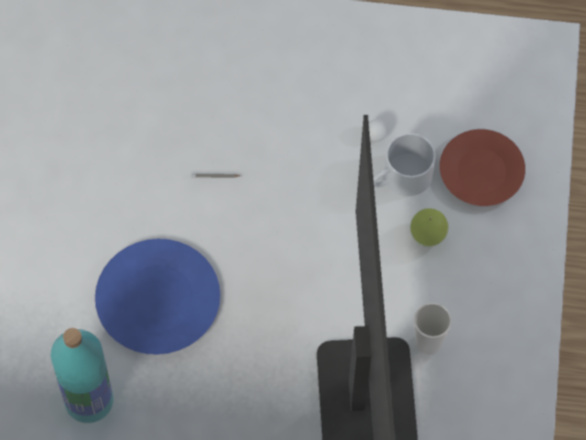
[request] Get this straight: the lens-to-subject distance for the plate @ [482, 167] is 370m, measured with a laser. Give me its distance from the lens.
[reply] It looks closer to 3.7m, so I'd double-check that 370m.
